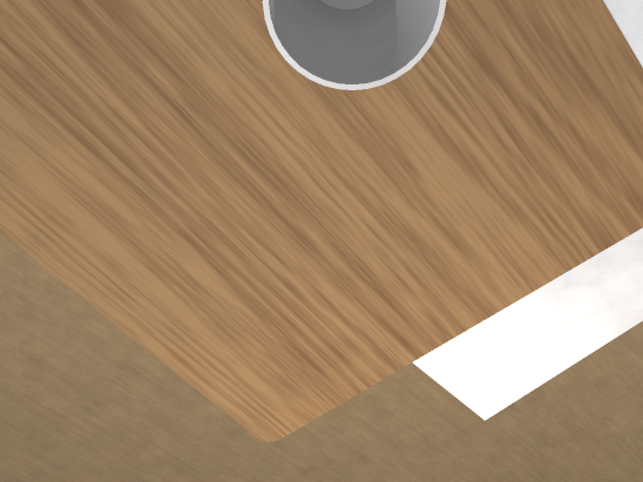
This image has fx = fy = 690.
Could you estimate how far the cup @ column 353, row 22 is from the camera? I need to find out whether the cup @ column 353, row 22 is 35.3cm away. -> It's roughly 42.3cm from the lens.
